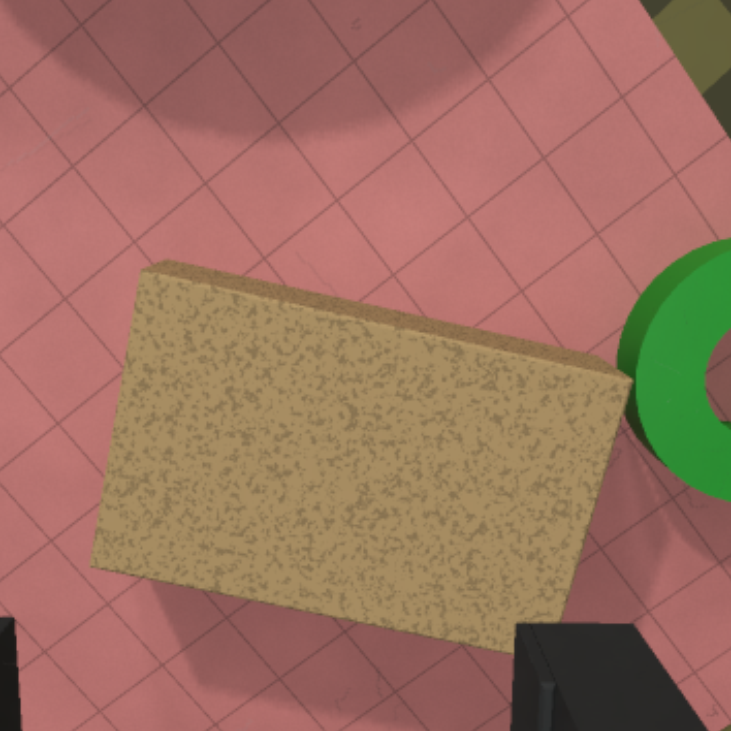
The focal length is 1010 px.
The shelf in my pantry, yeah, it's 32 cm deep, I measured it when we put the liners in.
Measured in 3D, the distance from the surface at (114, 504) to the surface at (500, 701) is 12.7 cm.
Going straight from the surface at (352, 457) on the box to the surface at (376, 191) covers 7.1 cm.
